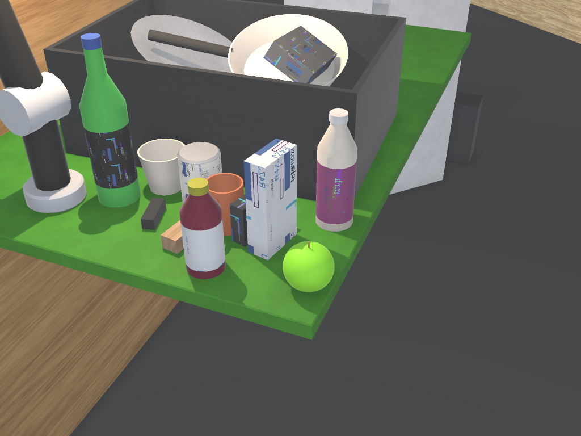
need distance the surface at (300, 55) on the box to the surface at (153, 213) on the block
Straight line: 39.2 cm.
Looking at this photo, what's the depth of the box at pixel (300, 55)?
118.9 cm or so.
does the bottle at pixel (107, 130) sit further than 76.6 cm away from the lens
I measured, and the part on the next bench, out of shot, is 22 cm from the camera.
yep
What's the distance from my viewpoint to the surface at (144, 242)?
Depth: 108.1 cm.
